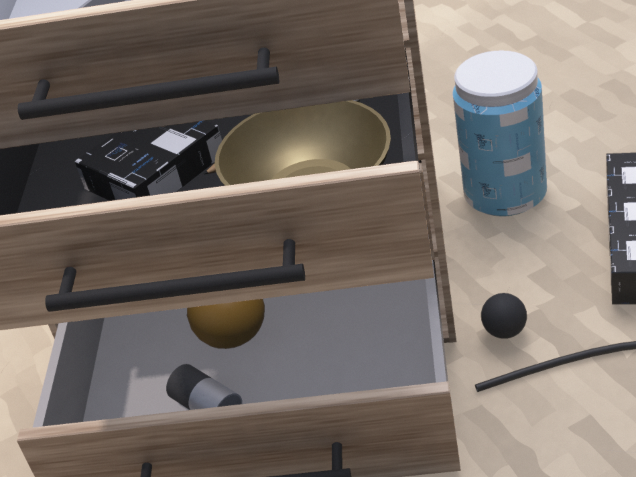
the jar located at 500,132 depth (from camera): 108 cm
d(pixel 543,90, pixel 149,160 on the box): 57 cm
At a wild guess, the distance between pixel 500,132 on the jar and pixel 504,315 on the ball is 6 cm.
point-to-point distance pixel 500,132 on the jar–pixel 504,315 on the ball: 18 cm
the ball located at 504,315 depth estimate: 100 cm
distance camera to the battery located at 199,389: 98 cm
